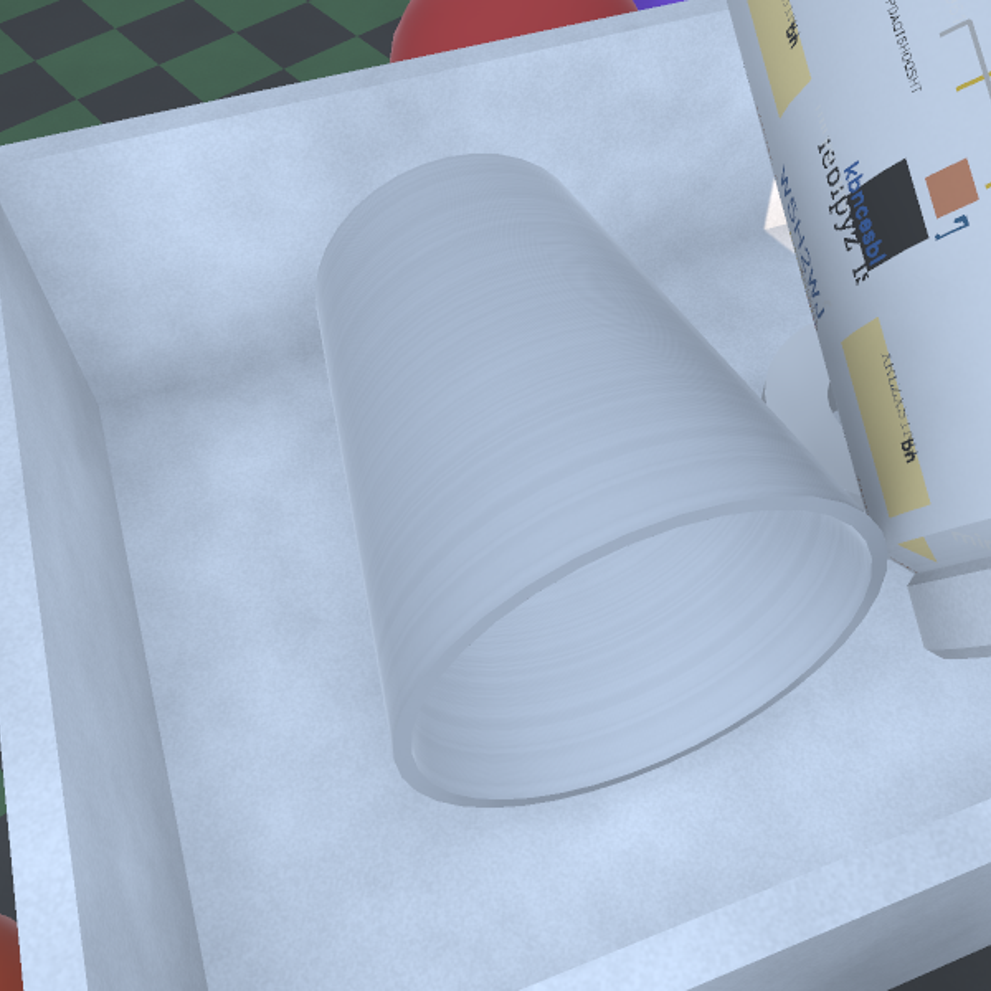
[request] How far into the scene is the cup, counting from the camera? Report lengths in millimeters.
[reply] 162
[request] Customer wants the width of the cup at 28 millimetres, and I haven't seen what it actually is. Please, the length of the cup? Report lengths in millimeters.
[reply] 120
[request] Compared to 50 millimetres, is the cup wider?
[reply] yes
